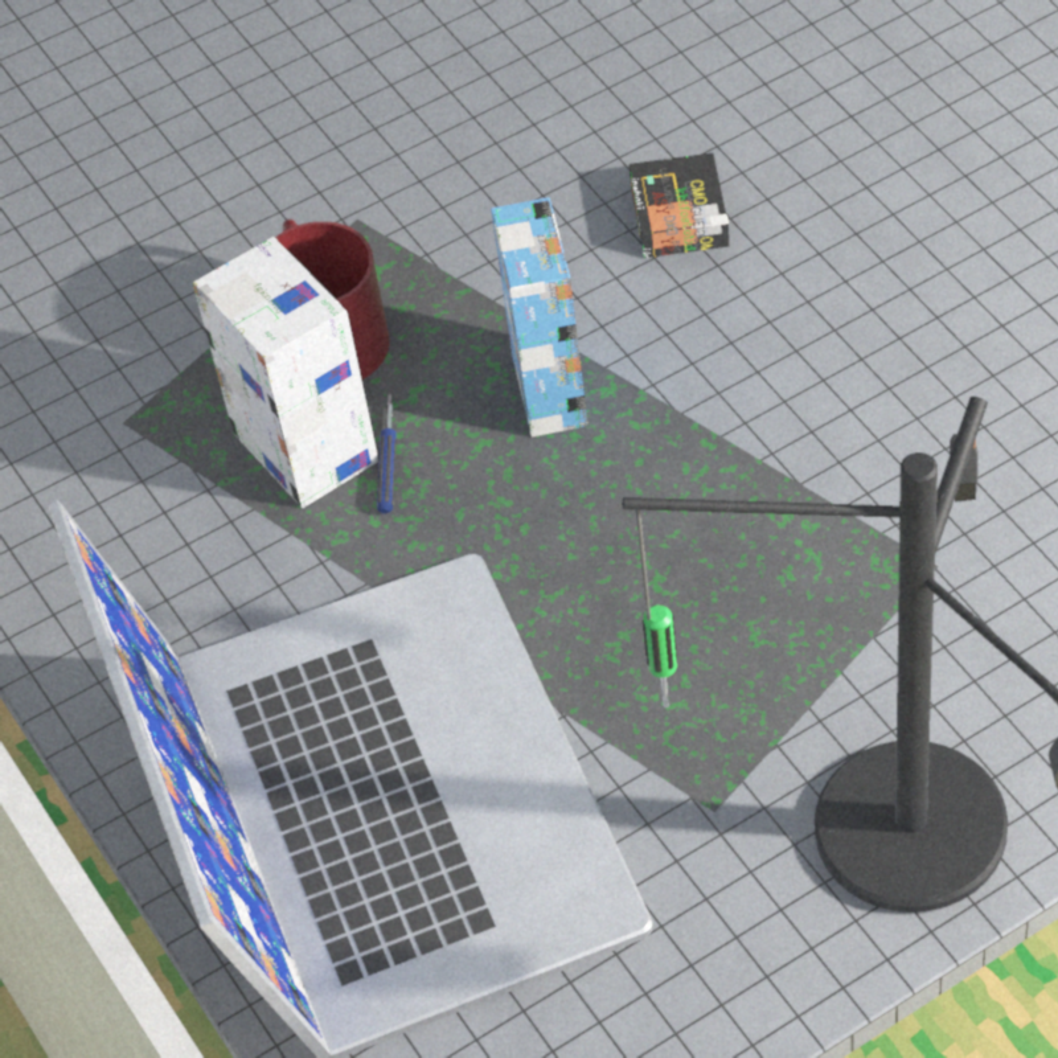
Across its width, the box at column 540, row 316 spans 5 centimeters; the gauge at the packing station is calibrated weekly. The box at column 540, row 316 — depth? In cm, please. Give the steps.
Real size = 5.0 cm (as stated)
Edges: (508, 321), (572, 312)
Size in the image = sqrt((572 - 508)**2 + (321 - 312)**2) = 65 px
Focal length ~ 2980 px
Distance from the camera = focal length * real size / size in the image = 2980 * 5.0 / 65 = 229.2 cm
